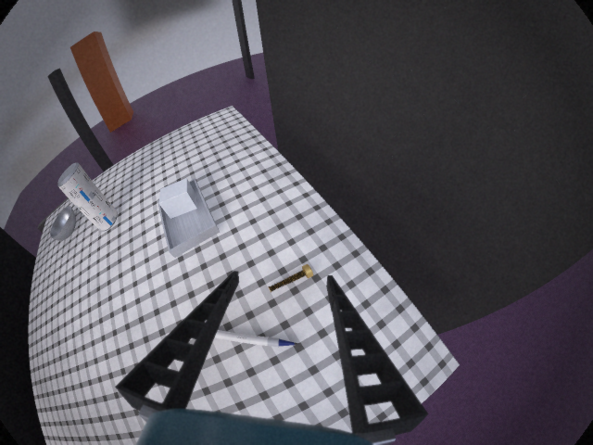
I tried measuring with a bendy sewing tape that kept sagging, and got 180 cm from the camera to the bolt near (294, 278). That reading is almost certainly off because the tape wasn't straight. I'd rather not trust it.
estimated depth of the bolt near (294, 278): 23.2 cm
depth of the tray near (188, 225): 29.4 cm
